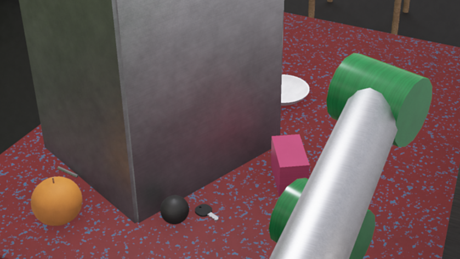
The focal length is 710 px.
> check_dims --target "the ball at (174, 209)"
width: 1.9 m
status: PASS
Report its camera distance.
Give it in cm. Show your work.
1.9 m can't be right, so I'll go by the picture.
Actual span: about 4.3 cm
Edges: (160, 209), (188, 209)
Span in pixels = 188 - 160 = 28 px
Distance = focal length * actual span / span in pixels = 710 * 4.3 / 28 = 109.0 cm
